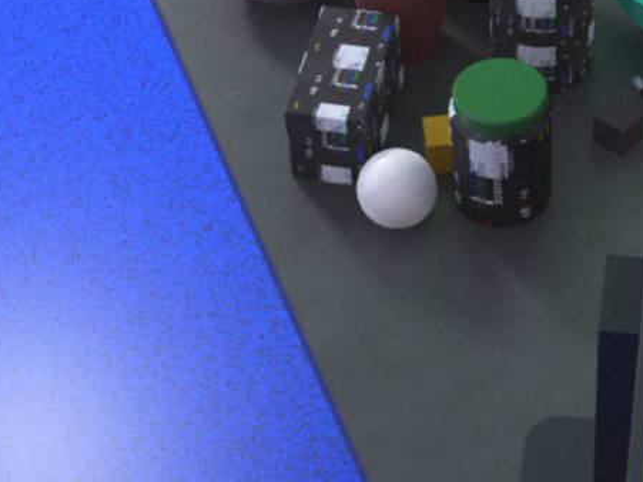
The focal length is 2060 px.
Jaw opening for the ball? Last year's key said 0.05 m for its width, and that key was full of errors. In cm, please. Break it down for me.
Distance ~ 152.6 cm
Endpoints: (358, 188), (435, 188)
Size in pixels = 435 - 358 = 77 px
True size = distance * size in pixels / focal length = 152.6 * 77 / 2060 = 5.7 cm
